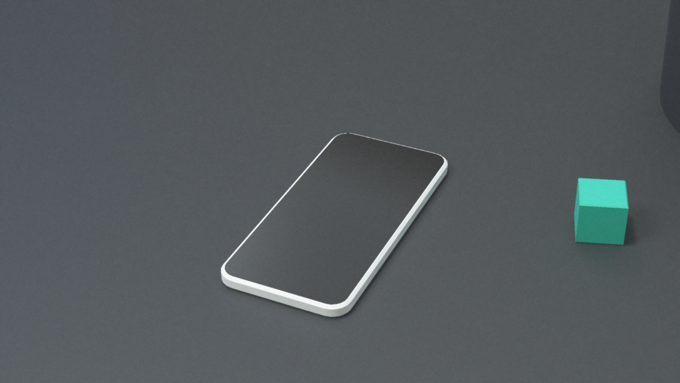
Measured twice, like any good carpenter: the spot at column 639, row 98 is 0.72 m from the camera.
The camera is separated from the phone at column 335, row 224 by 0.614 m.
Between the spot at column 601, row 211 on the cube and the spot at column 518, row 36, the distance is 0.212 m.
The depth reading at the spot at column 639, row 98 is 0.72 m.
